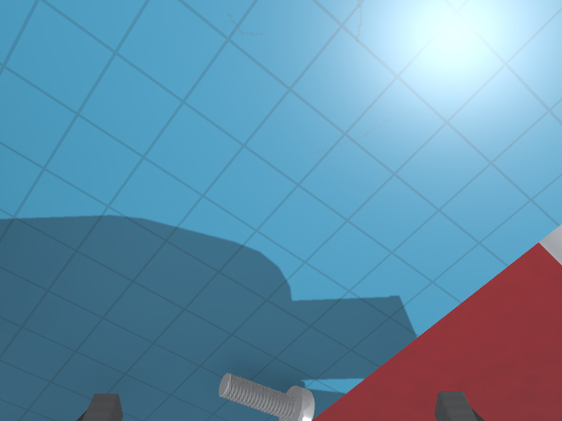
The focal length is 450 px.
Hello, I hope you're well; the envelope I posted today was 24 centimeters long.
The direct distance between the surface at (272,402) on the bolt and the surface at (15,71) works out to 9 centimeters.
